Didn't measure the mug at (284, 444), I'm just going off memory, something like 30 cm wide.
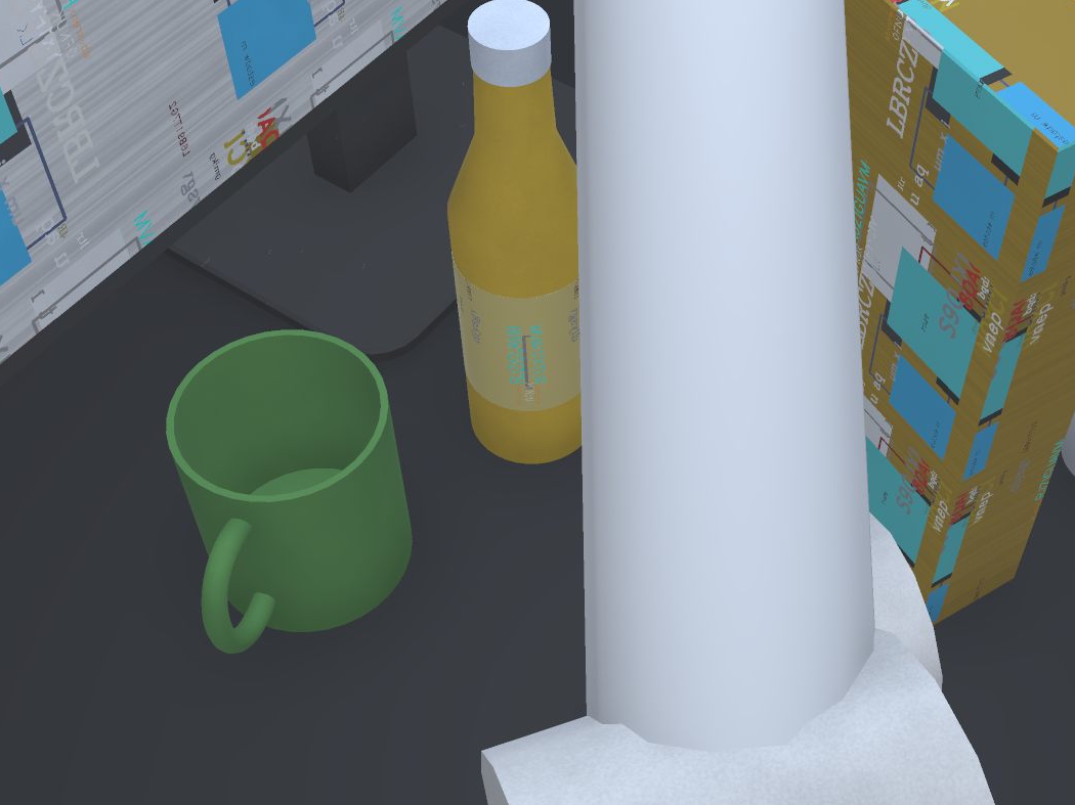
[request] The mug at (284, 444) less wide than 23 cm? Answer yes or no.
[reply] Yes.
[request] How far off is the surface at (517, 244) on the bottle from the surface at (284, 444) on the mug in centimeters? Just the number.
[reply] 16.2
